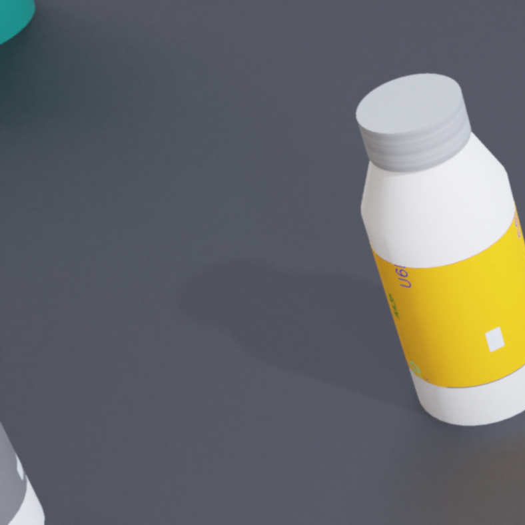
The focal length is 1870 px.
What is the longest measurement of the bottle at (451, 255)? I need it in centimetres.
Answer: It measures roughly 10.8 centimetres.
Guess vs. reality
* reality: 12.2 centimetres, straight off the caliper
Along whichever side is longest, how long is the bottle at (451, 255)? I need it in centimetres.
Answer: It's 12.2 centimetres, as stated.
